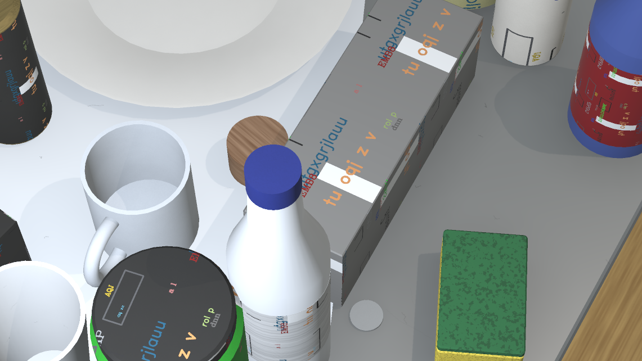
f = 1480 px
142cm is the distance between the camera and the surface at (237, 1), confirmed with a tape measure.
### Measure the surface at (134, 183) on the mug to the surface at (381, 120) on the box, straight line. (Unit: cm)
23.6

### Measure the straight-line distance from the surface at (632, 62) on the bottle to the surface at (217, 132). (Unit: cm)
38

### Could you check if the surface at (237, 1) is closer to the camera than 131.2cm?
No.

